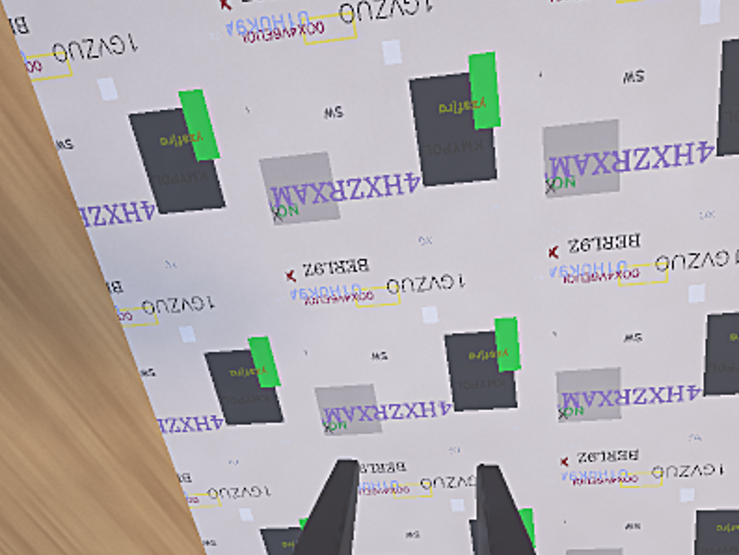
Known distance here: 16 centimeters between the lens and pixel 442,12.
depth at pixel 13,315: 21.8 centimeters
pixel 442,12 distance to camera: 16 centimeters
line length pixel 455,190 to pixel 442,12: 4.5 centimeters
